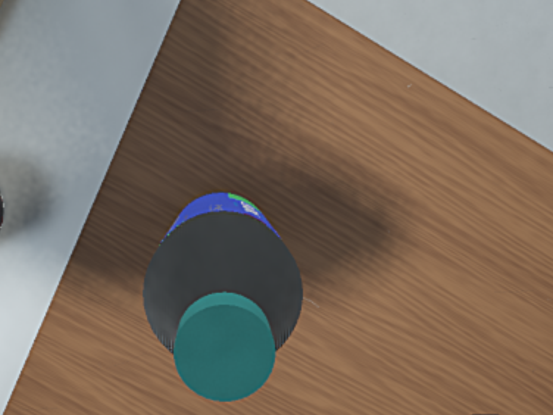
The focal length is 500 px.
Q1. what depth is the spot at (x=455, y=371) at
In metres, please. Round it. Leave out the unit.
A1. 0.37

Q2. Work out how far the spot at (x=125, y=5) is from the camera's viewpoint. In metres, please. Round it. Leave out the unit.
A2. 0.32

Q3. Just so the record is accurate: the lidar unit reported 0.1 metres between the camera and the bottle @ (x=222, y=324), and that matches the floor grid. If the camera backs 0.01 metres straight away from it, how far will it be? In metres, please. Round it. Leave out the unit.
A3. 0.11

